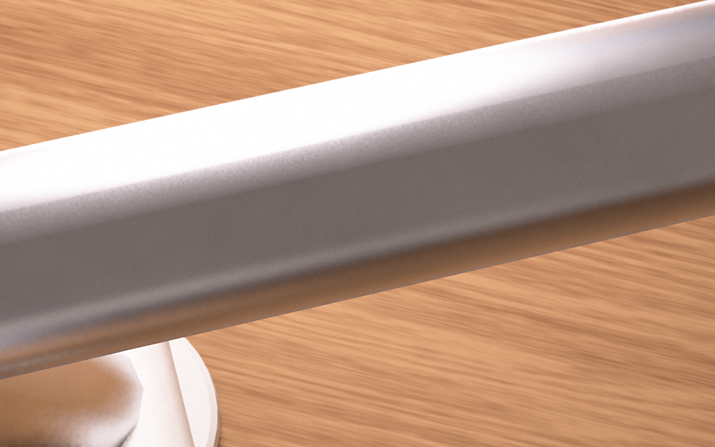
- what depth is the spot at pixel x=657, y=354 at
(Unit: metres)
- roughly 1.173 m
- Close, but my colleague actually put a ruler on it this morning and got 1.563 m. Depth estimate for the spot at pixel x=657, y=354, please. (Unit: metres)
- 1.563 m
